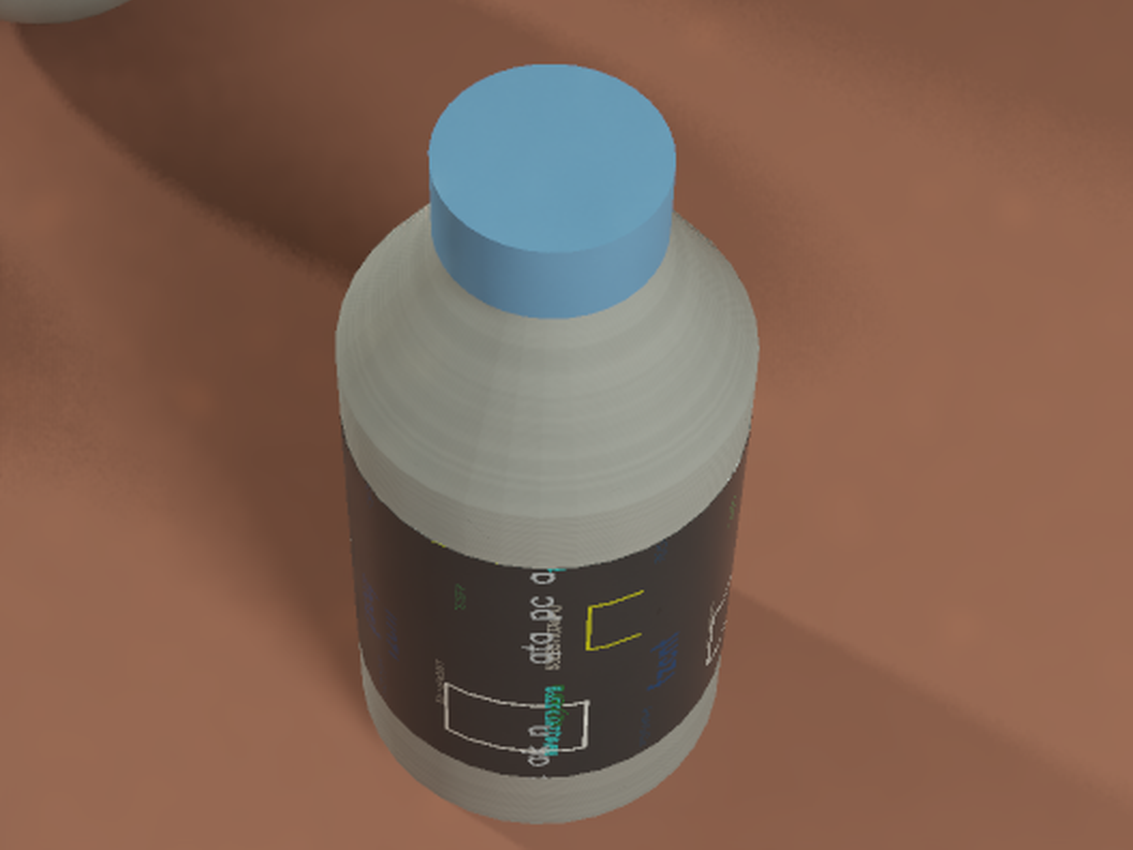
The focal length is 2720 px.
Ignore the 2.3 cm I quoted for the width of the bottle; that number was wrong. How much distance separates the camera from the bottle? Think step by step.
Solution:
Actual size ≈ 5.4 cm
Edge pixels: (342, 444), (747, 444)
Size in the image = 747 − 342 = 405 px
Distance = focal length × actual size ÷ size in the image = 2720 × 5.4 ÷ 405 = 36.3 cm
